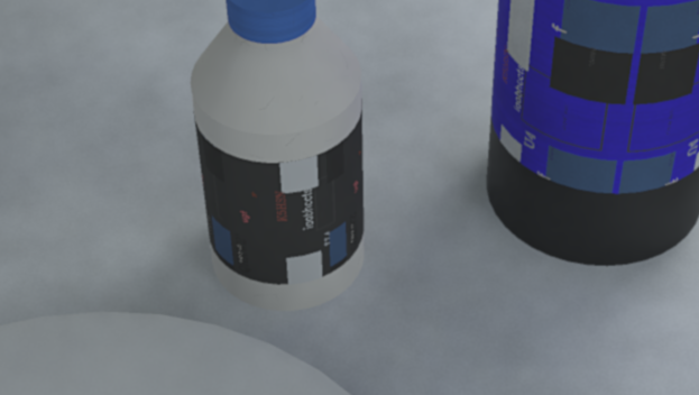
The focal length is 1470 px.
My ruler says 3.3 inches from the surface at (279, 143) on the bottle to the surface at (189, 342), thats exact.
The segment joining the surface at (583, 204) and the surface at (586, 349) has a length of 2.1 inches.
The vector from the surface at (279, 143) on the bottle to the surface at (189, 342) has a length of 3.3 inches.
